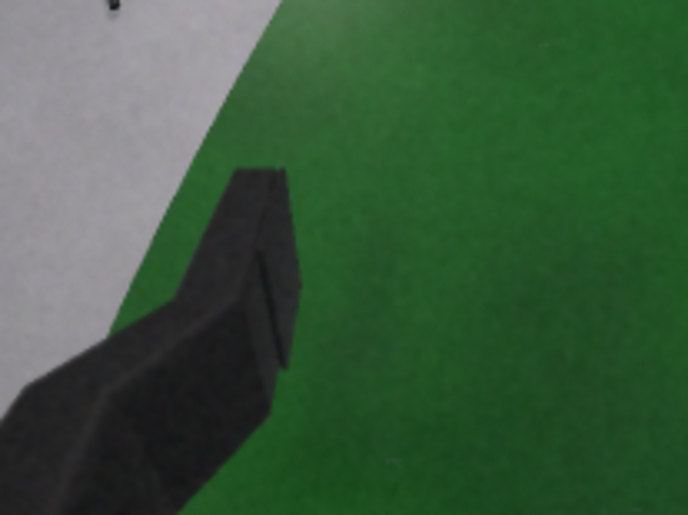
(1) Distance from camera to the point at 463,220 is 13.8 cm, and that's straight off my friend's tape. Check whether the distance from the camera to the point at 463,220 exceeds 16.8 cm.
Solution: No
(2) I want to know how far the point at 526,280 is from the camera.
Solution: 13.7 cm.
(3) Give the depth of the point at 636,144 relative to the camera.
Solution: The depth is 15 cm.
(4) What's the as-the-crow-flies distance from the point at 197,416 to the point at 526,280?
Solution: 9.1 cm
